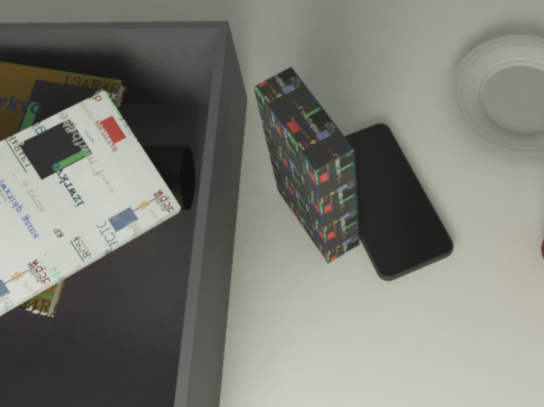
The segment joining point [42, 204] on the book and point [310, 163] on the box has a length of 228 mm.
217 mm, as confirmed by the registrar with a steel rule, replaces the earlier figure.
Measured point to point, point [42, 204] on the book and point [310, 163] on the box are 217 mm apart.
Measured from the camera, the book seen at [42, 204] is 641 mm away.
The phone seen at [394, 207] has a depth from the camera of 718 mm.
